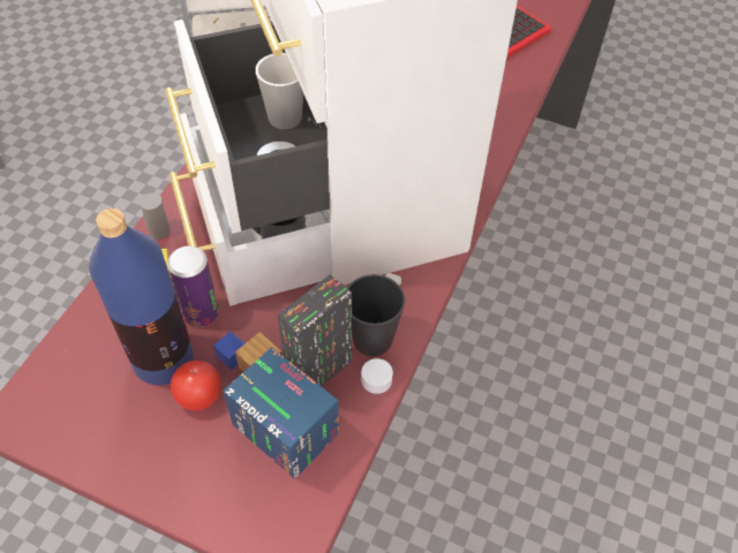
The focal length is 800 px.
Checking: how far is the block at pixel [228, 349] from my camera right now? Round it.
1.12 m.
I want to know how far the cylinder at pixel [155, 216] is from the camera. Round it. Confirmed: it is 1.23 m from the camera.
1.23 m from the camera.
